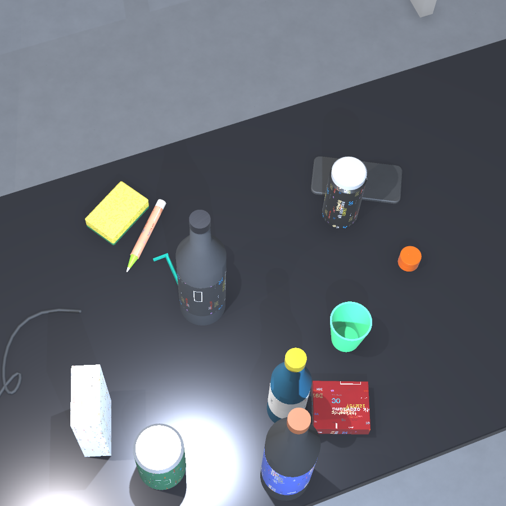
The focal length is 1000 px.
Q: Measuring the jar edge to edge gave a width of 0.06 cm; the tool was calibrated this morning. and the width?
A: About 0.06 m, going by the photo. Is 0.06 cm a typo?
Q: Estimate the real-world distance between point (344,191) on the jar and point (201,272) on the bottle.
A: 0.3 m
